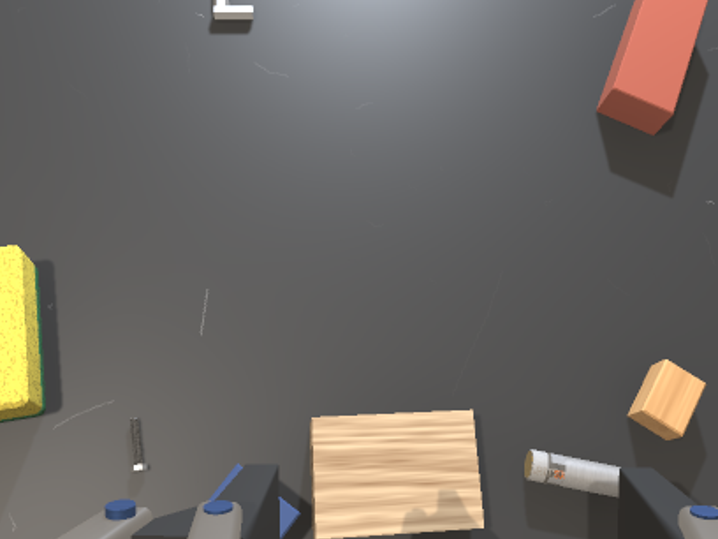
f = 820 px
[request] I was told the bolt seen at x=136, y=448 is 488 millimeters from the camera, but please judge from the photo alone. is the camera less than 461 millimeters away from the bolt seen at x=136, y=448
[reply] Yes
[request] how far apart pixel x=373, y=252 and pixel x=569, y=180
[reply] 120 millimeters
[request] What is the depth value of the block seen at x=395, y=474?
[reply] 367 millimeters
